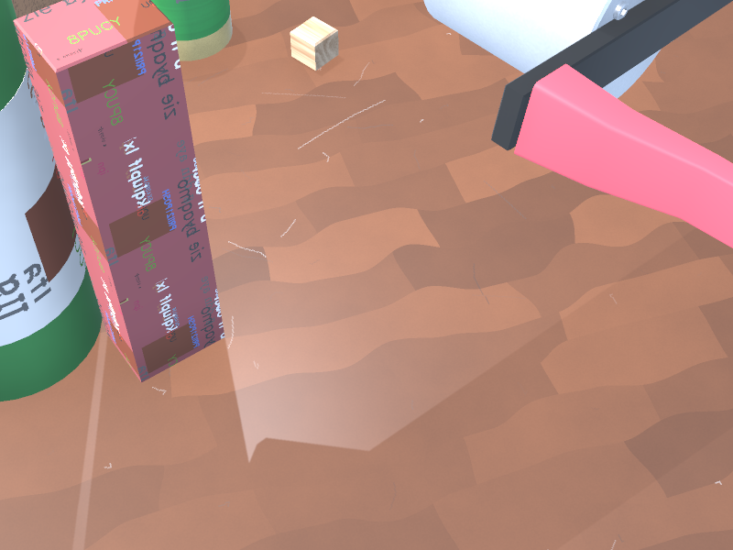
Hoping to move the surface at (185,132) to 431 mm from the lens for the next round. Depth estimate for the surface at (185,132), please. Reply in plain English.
The distance from the camera to the surface at (185,132) is 424 mm.
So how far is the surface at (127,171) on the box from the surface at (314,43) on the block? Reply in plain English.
Taking depth into account, the surface at (127,171) on the box and the surface at (314,43) on the block are 244 mm apart.
